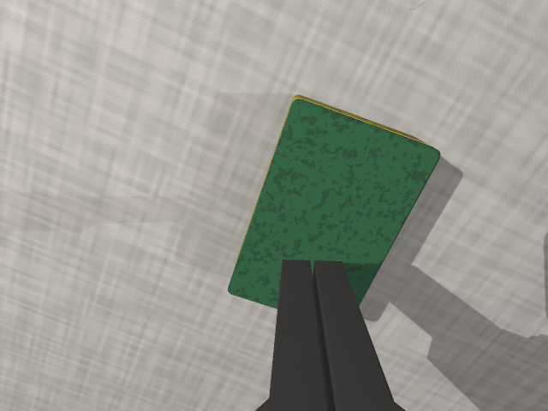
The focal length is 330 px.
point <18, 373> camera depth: 21.4 centimeters.
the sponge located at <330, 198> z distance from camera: 12.6 centimeters.
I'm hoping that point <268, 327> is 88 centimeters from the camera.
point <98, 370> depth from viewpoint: 20.9 centimeters.
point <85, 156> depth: 15.7 centimeters.
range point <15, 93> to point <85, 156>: 3.8 centimeters.
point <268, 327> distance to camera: 18.8 centimeters.
